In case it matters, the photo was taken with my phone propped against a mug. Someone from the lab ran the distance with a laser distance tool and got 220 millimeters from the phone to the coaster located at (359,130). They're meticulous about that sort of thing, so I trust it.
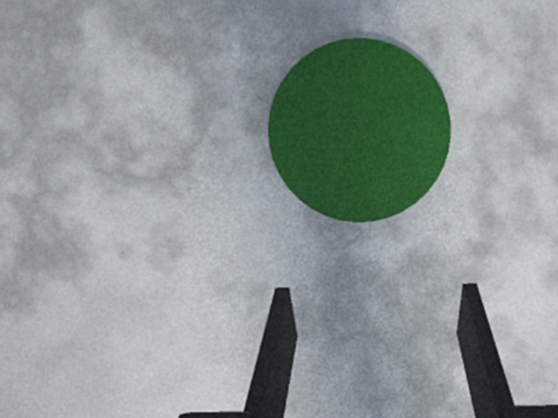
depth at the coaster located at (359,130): 220 millimeters.
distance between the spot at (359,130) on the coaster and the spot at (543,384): 179 millimeters.
